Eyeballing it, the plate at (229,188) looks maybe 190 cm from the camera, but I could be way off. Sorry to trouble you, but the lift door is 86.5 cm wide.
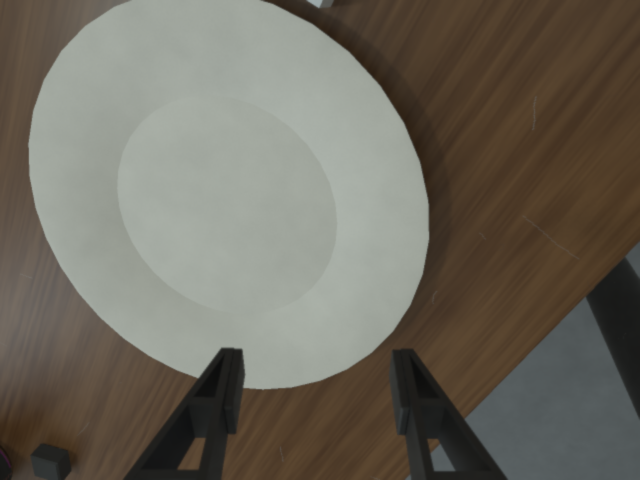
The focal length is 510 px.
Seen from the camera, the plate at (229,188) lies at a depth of 29.3 cm.
